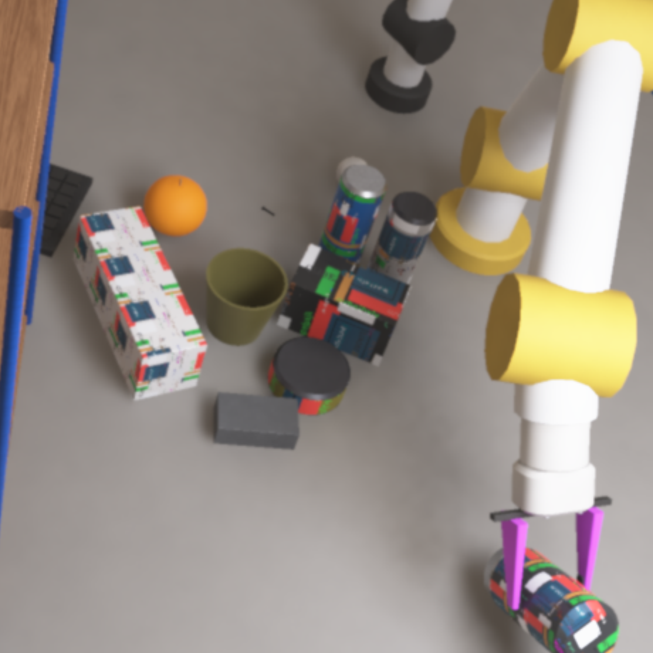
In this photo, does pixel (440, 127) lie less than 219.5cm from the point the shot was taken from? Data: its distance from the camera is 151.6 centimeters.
yes
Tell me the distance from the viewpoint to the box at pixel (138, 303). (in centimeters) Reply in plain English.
It's 114.9cm away.
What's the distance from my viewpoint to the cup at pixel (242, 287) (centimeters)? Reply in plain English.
The depth is 124.3cm.
